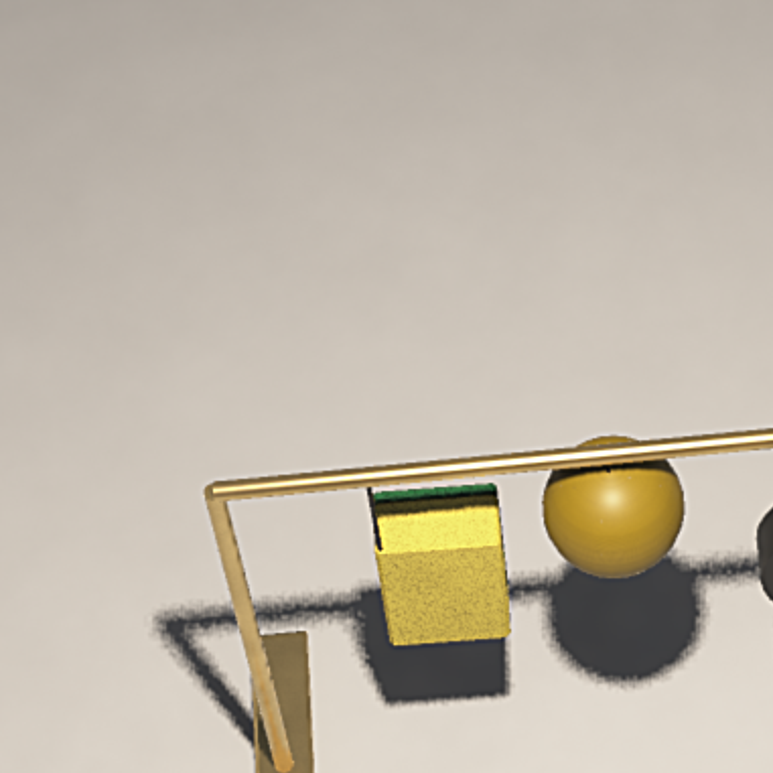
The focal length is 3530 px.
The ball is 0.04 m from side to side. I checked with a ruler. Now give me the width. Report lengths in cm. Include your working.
Physical size = 4.0 cm (from the question)
There's nothing to calculate: the width is 4.0 cm.
